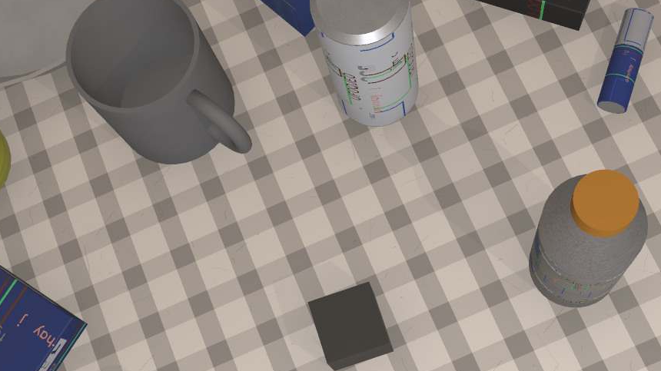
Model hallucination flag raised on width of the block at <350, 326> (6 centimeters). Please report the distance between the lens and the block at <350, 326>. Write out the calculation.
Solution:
True span ≈ 3.8 cm
Opposite edges: (319, 337), (381, 316)
Apparent span = √((381 − 319)² + (337 − 316)²) = 65 px
Focal length ≈ 1020 px
Depth = focal length × true span / apparent span = 1020 × 3.8 / 65 = 59.6 cm
